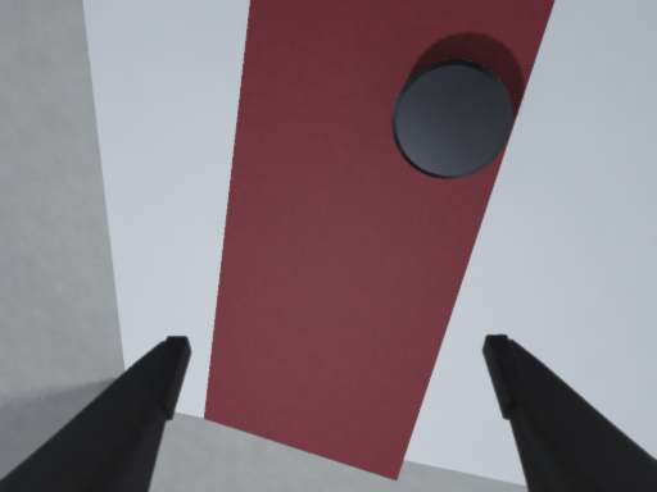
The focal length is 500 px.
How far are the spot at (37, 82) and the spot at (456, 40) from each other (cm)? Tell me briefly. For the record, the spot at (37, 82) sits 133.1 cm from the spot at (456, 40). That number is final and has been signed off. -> I get 133.1 cm.
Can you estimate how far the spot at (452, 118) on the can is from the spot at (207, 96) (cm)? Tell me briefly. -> It comes to 20.8 cm.
